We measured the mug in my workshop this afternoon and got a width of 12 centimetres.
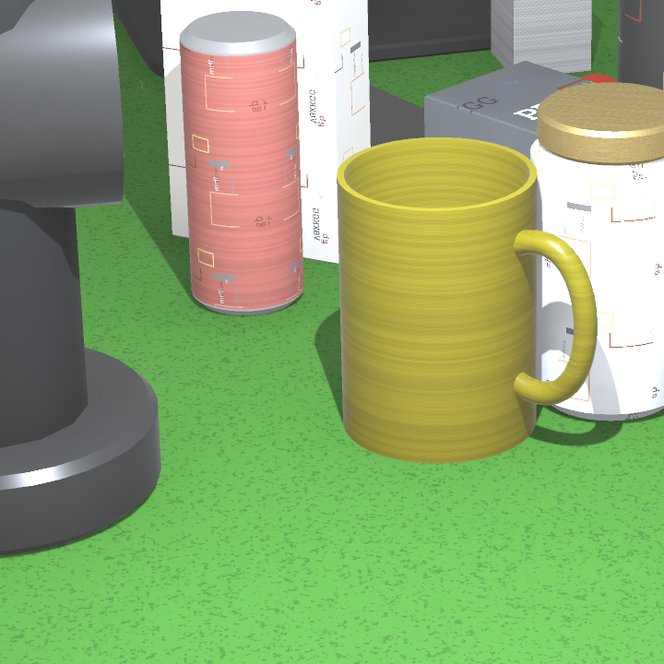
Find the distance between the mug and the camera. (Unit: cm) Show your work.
True span ≈ 12.0 cm (from the question)
Edge pixels: (340, 303), (594, 296)
Apparent span = √((594 − 340)² + (303 − 296)²) = 254 px
Focal length ≈ 2990 px
Depth = focal length × true span ÷ apparent span = 2990 × 12.0 ÷ 254 = 141.3 cm
